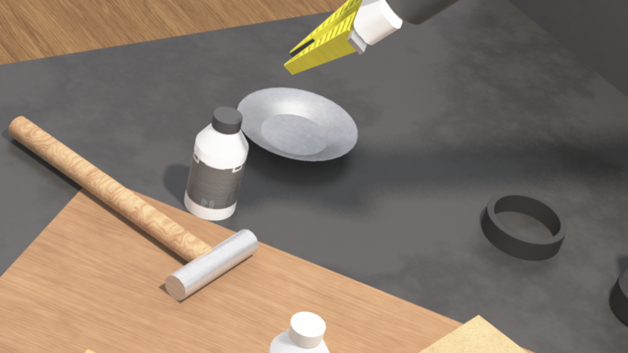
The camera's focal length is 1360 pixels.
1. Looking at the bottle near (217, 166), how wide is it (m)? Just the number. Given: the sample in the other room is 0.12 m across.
0.05
